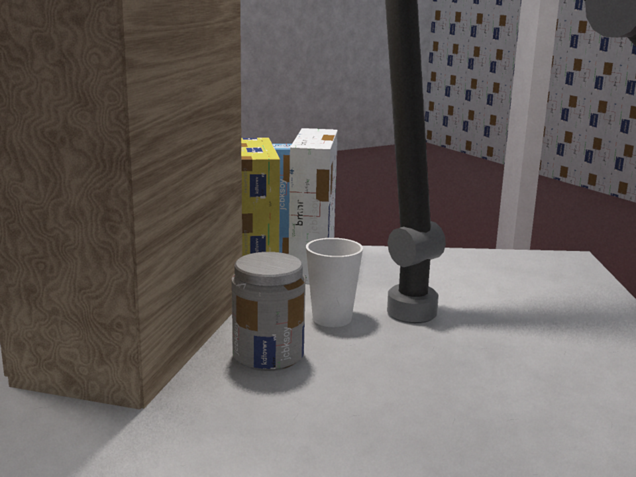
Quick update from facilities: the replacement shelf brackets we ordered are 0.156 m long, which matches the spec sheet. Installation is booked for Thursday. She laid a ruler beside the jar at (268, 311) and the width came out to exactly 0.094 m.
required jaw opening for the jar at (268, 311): 0.094 m
